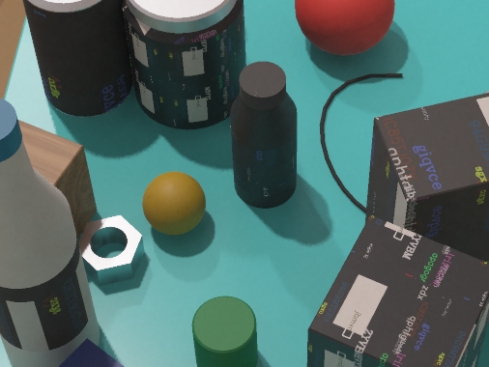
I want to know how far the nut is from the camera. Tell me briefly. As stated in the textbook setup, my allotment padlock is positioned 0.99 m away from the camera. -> 0.864 m or so.
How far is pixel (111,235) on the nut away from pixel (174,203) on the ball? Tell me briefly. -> It's about 0.053 m.
